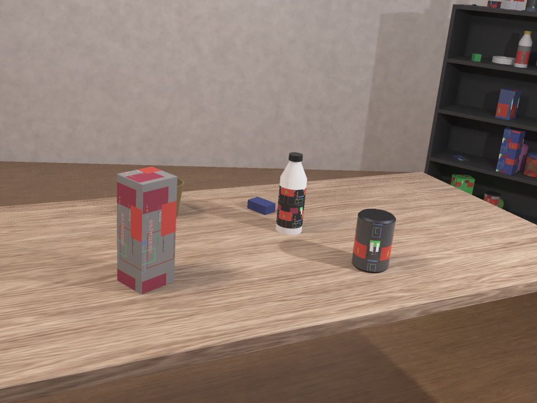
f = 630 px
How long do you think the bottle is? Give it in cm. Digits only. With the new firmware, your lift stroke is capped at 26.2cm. 18.1
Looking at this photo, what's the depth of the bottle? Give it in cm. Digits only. 134.7
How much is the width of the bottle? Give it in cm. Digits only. 5.5
